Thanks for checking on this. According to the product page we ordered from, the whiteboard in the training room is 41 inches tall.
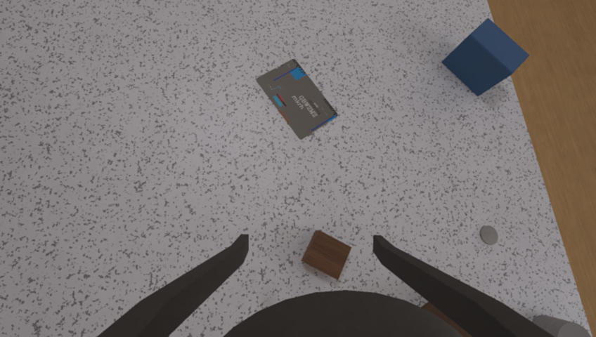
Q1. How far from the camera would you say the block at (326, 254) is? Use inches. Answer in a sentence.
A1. It's 9 inches away.

